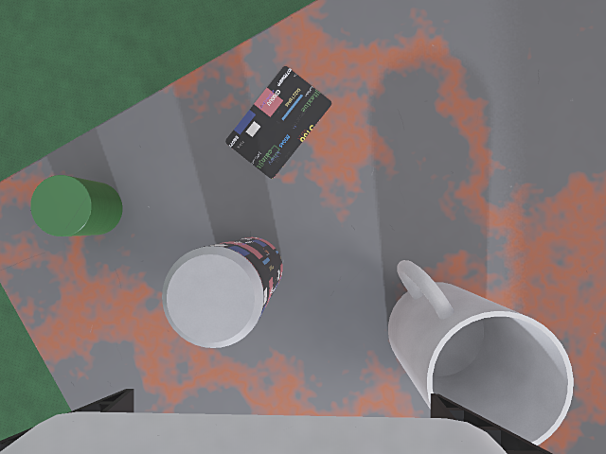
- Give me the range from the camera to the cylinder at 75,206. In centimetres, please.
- 27.1 centimeters
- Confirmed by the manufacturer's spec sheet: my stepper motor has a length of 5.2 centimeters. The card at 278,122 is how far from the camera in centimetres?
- 31.2 centimeters
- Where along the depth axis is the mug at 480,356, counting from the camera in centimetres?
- 30.2 centimeters
